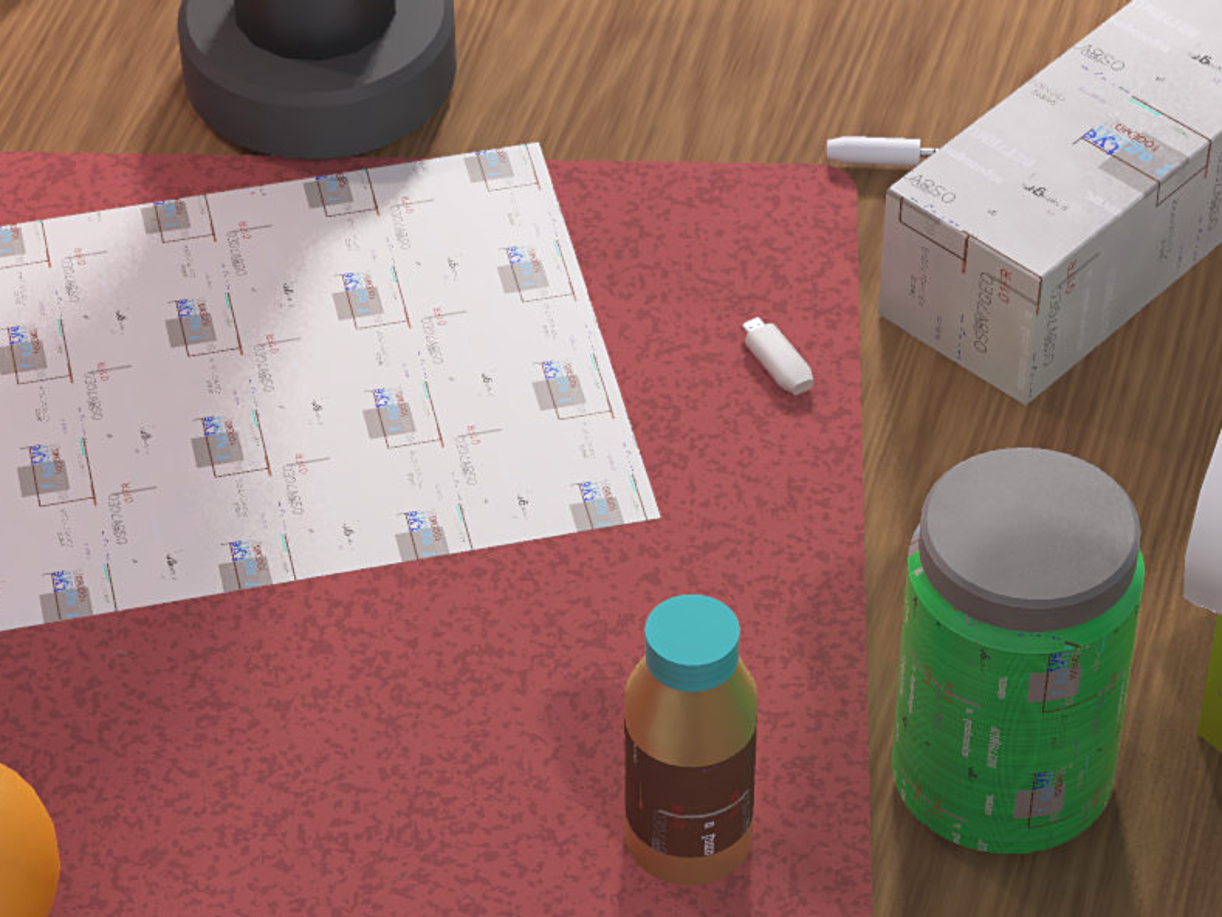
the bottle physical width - 0.04 m.
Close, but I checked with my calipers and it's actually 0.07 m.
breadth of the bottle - 0.07 m.
